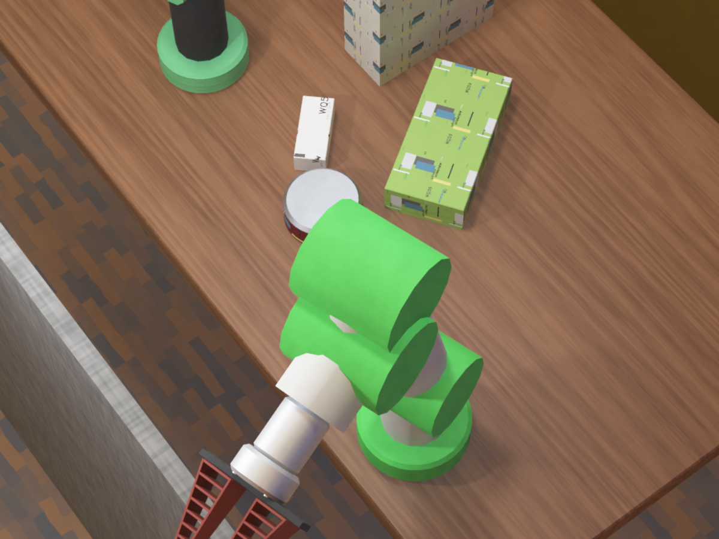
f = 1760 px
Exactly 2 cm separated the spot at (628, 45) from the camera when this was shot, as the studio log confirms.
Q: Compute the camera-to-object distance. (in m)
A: I think there's been a mix-up: it looks like 2.02 m, not 2 cm.
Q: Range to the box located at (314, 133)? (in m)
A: Its depth is about 1.93 m.
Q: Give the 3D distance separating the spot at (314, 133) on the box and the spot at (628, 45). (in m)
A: roughly 0.38 m
